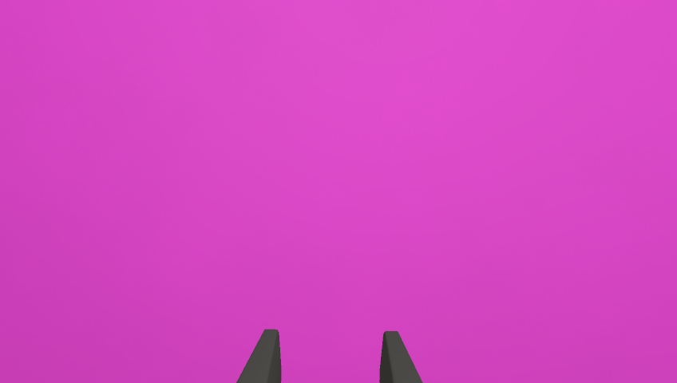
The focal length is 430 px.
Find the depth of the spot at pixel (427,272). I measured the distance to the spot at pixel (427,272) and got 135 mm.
135 mm

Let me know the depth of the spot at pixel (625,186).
129 mm

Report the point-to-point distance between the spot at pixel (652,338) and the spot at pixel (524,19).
110 mm

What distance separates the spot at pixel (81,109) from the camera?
125 mm

